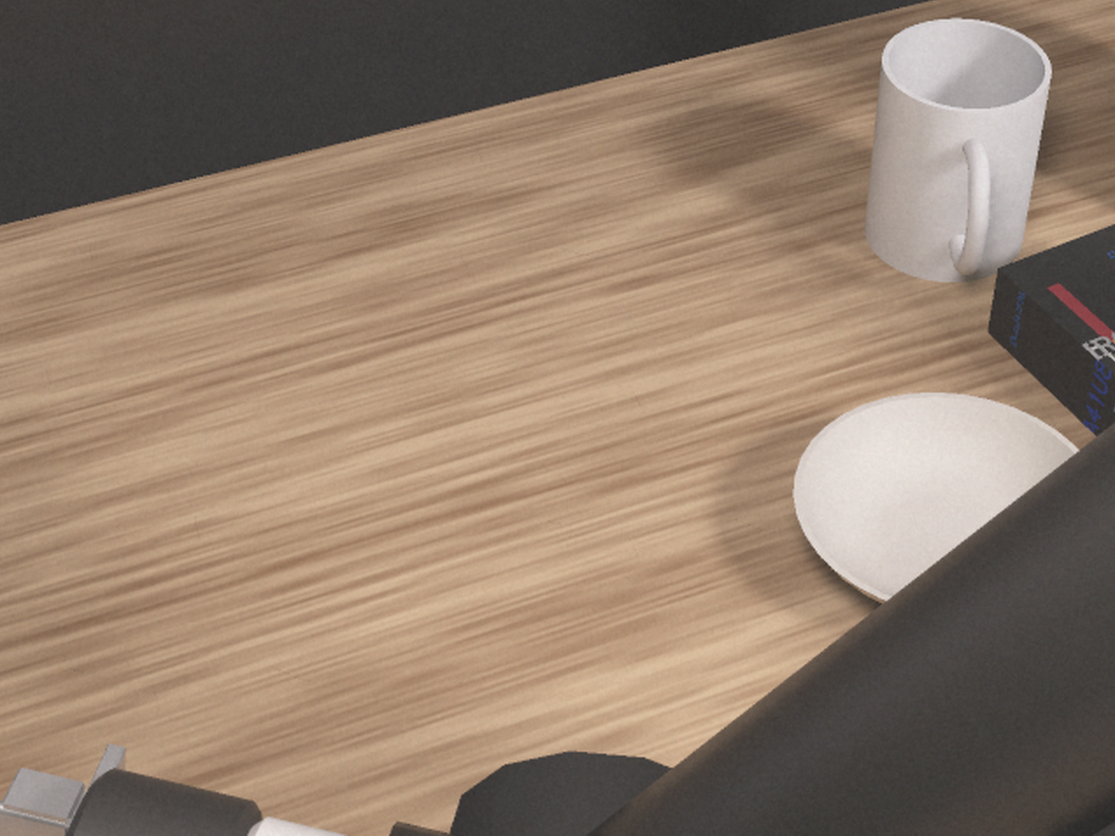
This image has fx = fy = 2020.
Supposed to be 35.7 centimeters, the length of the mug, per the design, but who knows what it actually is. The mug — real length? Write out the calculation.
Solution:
Depth ≈ 98.2 cm
Endpoints: (931, 280), (974, 20)
Span in the image = √((974 - 931)² + (280 - 20)²) = 264 px
Physical span = depth × span in the image / focal length = 98.2 × 264 / 2020 = 12.8 cm
